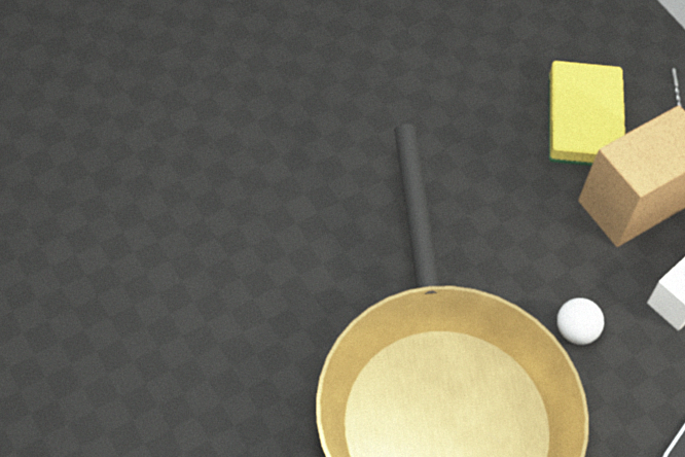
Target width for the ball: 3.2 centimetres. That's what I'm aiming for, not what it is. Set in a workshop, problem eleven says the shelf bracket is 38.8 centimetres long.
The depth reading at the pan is 115.1 centimetres.
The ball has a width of 4.1 centimetres.
